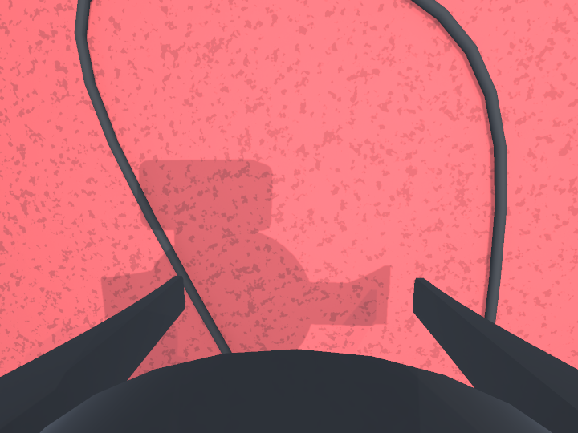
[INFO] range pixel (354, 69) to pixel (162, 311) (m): 0.134
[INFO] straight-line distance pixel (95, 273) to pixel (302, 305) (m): 0.117
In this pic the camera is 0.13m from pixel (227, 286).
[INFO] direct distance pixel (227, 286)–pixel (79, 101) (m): 0.112
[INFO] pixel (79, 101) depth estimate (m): 0.122
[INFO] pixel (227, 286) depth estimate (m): 0.13
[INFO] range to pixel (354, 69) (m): 0.113
